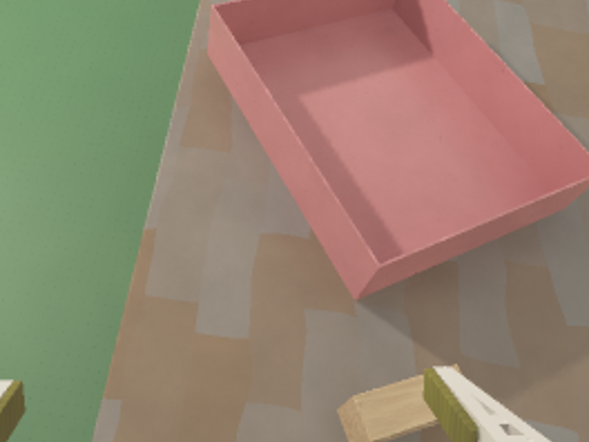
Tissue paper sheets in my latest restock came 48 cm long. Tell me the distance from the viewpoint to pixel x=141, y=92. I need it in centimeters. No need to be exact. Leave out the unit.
138
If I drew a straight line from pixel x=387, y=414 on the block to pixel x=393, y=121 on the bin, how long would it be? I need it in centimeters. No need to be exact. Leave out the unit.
30
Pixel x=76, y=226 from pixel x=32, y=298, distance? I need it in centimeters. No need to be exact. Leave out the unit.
18
